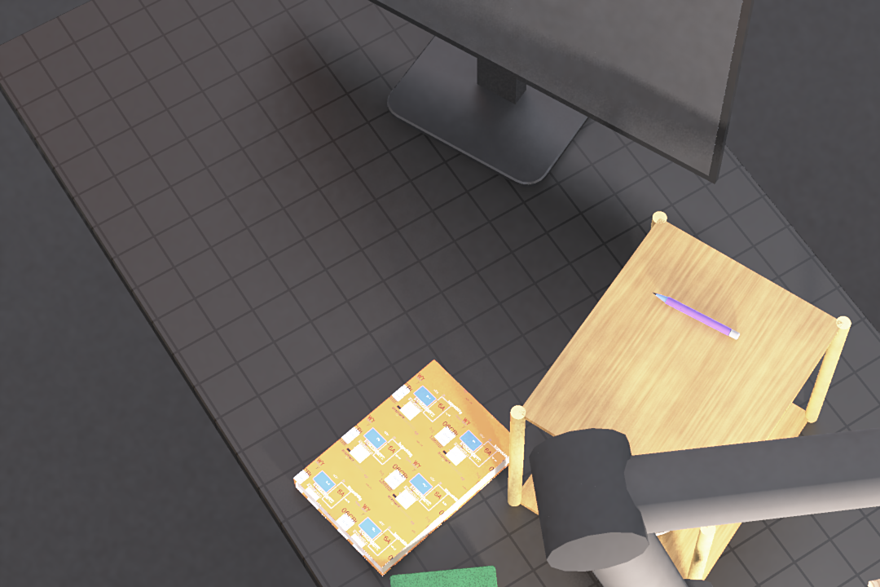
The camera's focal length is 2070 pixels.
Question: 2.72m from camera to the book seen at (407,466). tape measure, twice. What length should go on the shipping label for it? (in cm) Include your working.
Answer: Distance from the camera ≈ 272.0 cm (from the question)
Endpoints: (336, 528), (478, 403)
Size in the image = sqrt((478 - 336)^2 + (528 - 403)^2) = 189 px
Real size = distance from the camera * size in the image / focal length = 272.0 * 189 / 2070 = 24.8 cm
